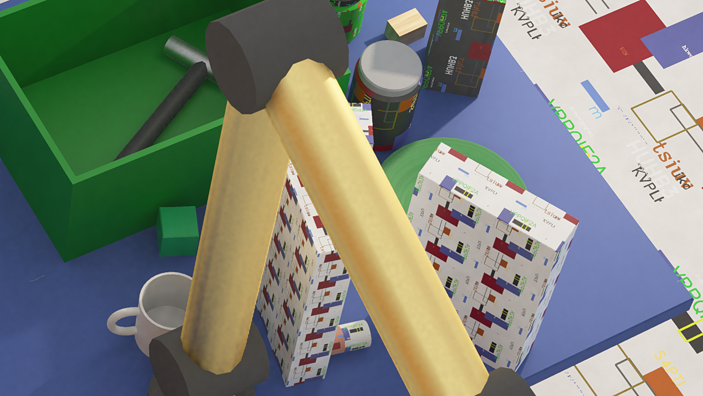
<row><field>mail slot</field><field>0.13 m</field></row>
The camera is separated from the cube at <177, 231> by 3.41 m.
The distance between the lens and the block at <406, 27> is 3.66 m.
